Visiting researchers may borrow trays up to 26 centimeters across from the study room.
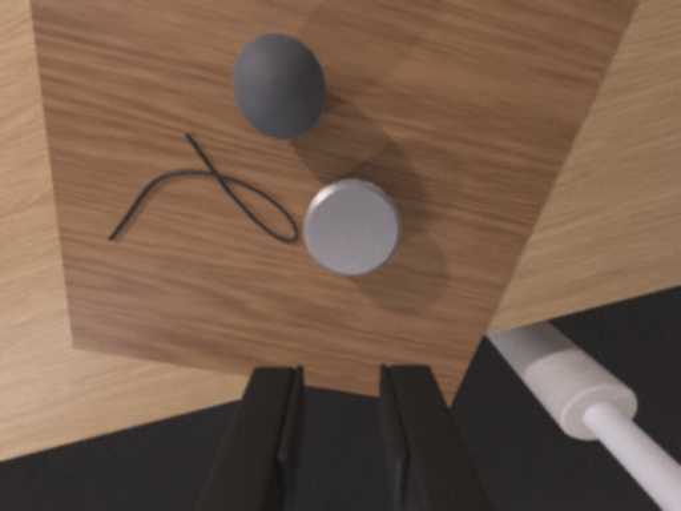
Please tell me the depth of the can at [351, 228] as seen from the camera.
24.4 centimeters

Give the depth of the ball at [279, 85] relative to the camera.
17.9 centimeters

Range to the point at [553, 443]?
153.3 centimeters

